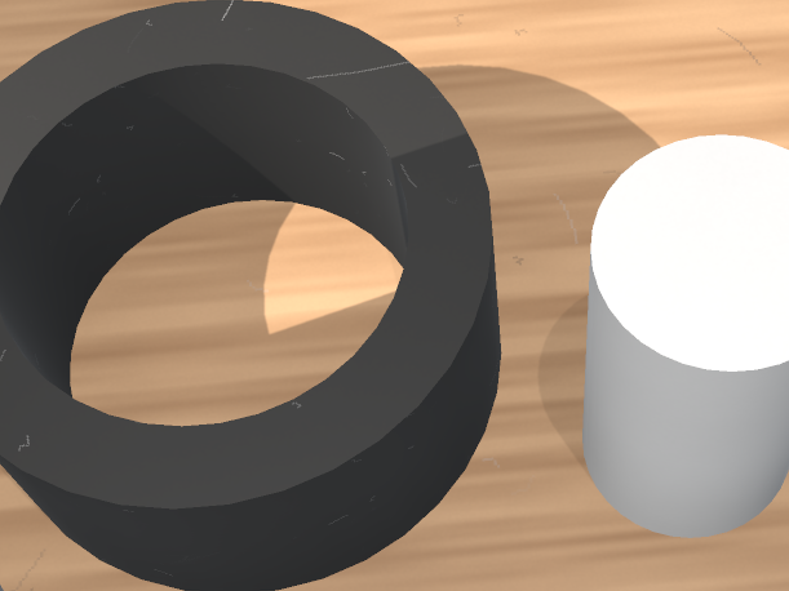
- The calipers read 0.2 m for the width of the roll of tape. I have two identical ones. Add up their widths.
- 0.4 m
